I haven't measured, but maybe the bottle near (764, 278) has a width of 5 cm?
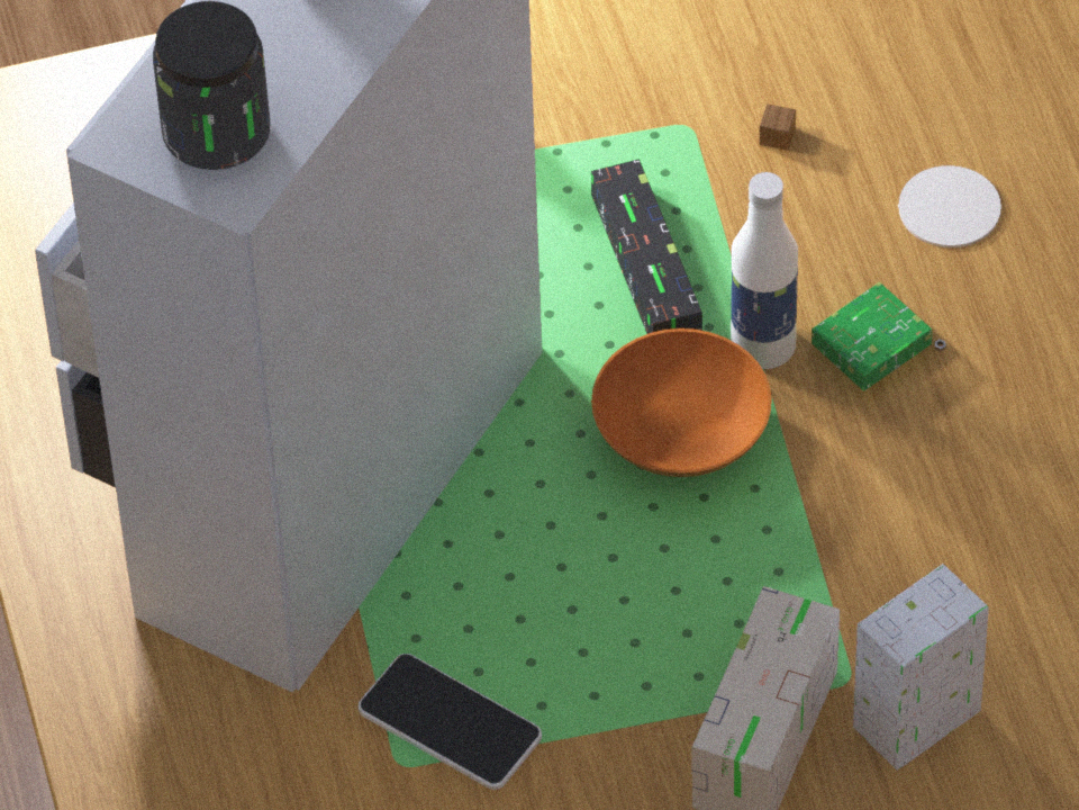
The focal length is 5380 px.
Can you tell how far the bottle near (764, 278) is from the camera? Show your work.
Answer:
True span ~ 5.9 cm
Edges: (731, 270), (797, 270)
Span in pixels = 797 - 731 = 66 px
Distance = focal length * true span / span in pixels = 5380 * 5.9 / 66 = 480.9 cm
